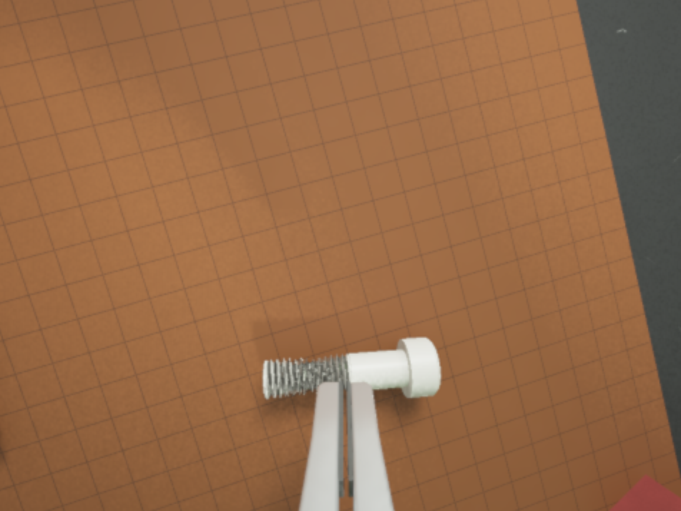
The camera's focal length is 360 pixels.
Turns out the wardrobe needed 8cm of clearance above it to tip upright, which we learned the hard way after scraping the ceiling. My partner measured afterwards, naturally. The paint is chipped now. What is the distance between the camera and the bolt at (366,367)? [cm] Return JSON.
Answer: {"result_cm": 15.1}
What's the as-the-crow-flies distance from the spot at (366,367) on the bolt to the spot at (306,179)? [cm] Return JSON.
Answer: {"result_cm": 8.6}
